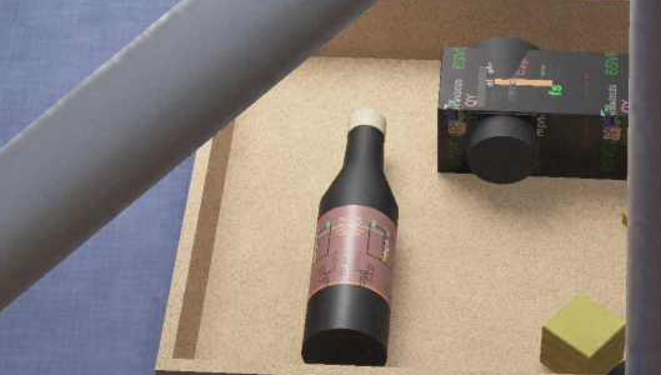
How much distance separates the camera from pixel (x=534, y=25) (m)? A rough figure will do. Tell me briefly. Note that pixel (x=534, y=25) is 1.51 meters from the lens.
No need to estimate: it's 1.51 meters.
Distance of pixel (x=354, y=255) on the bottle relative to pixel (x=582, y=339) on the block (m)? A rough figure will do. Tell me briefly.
I get 0.18 meters.
